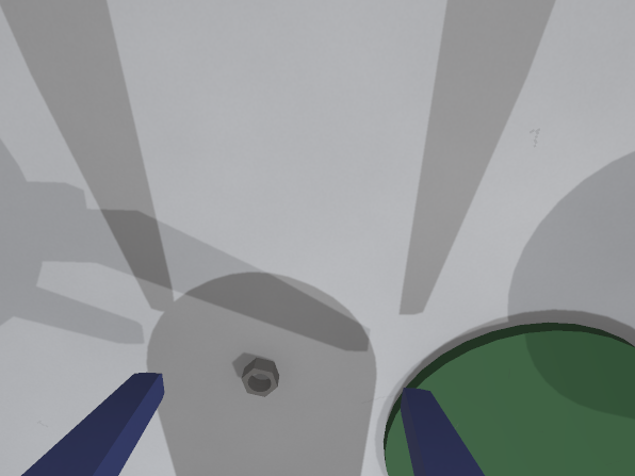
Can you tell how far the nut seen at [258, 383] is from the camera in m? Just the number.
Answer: 0.114
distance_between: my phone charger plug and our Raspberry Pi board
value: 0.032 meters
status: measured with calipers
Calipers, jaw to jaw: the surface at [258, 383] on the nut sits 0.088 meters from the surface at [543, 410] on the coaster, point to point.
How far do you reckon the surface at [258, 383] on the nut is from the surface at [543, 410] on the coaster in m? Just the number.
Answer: 0.088
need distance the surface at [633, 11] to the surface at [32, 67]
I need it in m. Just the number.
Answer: 0.133
